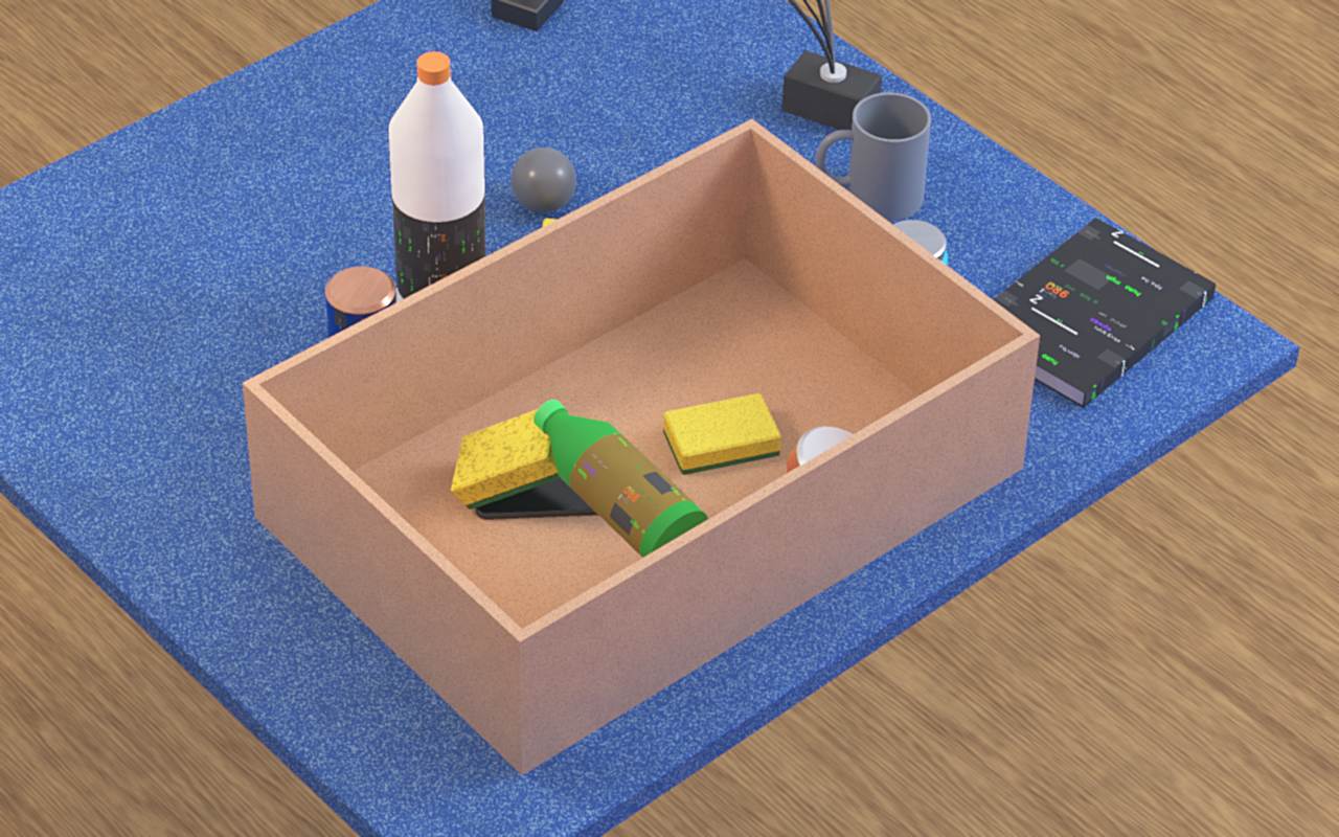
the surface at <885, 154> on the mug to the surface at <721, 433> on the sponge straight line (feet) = 1.3
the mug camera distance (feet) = 11.2
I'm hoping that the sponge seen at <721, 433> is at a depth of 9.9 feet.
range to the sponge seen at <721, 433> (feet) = 10.5
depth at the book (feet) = 11
